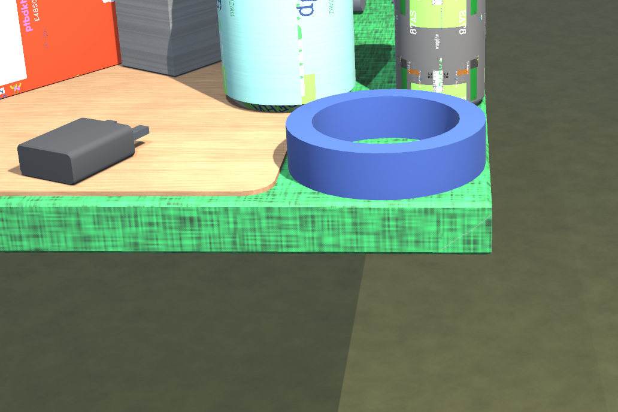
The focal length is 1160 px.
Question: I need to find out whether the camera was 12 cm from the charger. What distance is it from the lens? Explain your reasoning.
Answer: Actual size ≈ 5.9 cm
Endpoints: (23, 174), (130, 128)
Apparent size = sqrt((130 - 23)^2 + (174 - 128)^2) = 116 px
Distance = focal length * actual size / apparent size = 1160 * 5.9 / 116 = 59.0 cm
